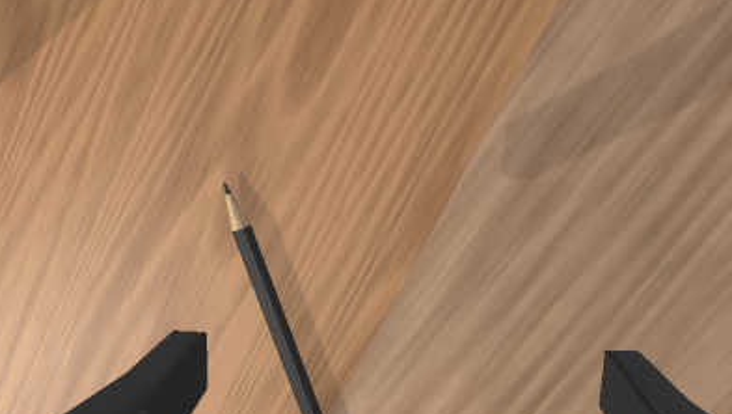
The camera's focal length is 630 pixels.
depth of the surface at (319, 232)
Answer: 8.9 in
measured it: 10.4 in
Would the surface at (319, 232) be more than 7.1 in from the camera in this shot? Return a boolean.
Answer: true
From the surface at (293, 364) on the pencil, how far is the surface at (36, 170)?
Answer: 5.5 in
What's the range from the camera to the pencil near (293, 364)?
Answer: 10.5 in
